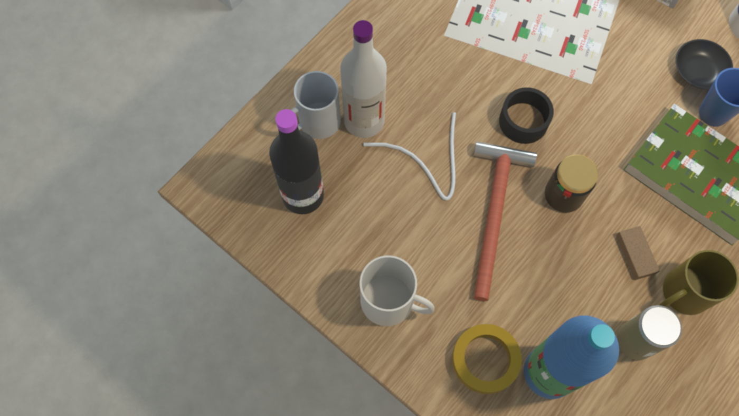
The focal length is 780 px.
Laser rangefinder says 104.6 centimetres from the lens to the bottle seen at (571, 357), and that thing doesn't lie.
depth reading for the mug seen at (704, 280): 134 centimetres
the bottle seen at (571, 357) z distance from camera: 104.6 centimetres
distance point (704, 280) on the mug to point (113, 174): 172.2 centimetres
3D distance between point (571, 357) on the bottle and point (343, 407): 119.2 centimetres
